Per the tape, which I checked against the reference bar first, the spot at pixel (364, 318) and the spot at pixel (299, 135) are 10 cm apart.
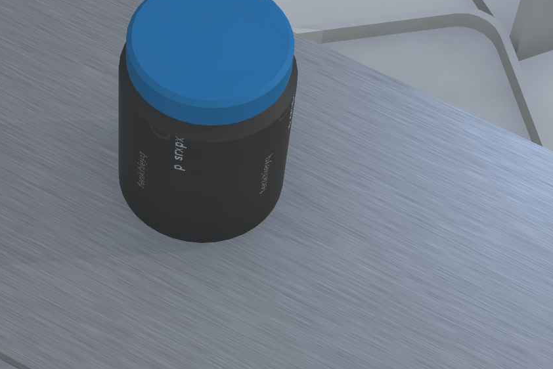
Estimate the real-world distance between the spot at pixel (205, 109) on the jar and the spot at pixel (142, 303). About 11 cm.
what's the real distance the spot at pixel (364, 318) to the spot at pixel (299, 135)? 10 cm.
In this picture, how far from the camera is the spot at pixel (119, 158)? About 73 cm.
